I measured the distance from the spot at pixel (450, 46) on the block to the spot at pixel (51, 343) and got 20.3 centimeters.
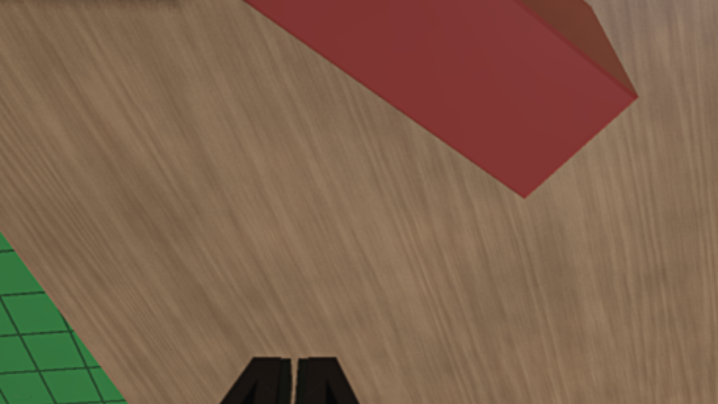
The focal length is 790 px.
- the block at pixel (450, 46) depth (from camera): 15.9 centimeters
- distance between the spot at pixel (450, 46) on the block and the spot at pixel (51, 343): 20.3 centimeters
